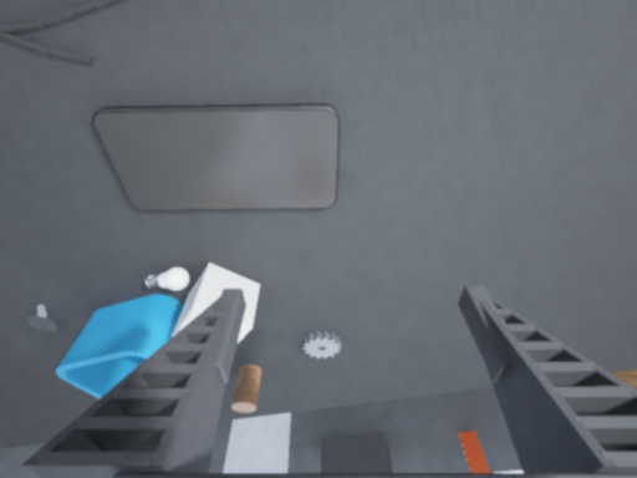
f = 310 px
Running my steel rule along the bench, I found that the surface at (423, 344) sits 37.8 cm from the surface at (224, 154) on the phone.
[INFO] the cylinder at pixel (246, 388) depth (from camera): 45.5 cm
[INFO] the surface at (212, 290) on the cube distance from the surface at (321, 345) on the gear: 18.7 cm
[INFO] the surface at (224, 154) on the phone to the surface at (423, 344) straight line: 37.8 cm
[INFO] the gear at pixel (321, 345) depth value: 43.1 cm
